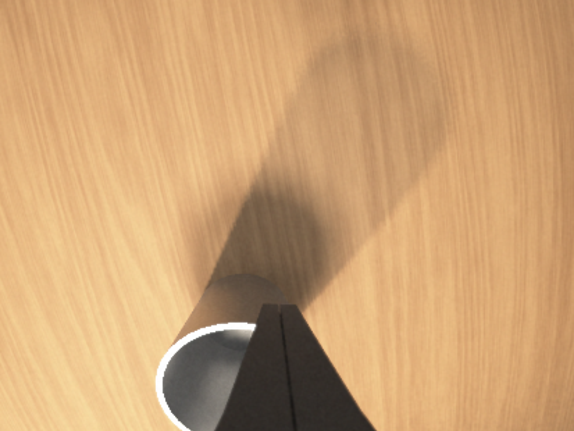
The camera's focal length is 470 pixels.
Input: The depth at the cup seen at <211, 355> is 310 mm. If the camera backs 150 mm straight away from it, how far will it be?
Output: 460 mm
